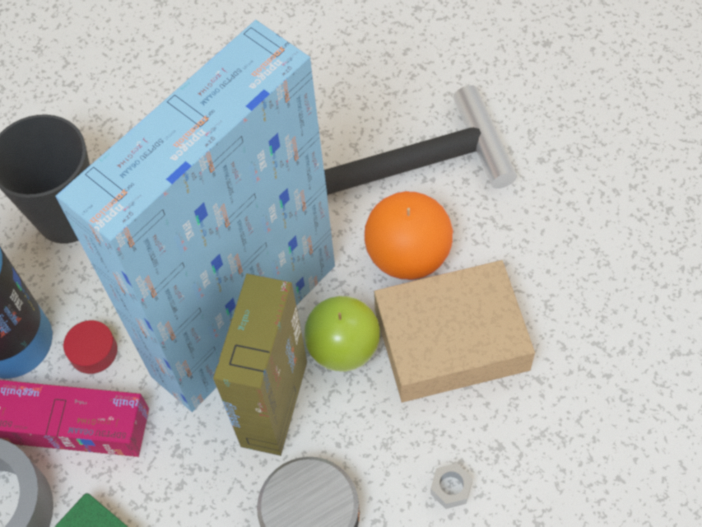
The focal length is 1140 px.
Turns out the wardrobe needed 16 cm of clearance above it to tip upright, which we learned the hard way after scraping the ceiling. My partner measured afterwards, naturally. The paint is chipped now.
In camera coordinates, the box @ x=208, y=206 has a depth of 81.7 cm.
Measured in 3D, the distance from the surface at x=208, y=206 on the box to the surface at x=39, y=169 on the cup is 34.8 cm.
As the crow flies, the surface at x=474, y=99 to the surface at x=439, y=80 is 6.1 cm.
